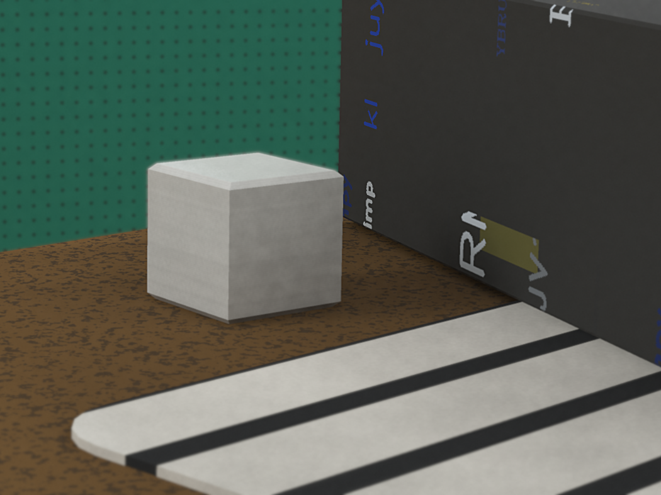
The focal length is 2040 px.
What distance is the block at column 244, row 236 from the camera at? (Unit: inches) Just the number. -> 15.7
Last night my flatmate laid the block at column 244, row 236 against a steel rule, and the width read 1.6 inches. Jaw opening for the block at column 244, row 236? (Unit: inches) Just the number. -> 1.6
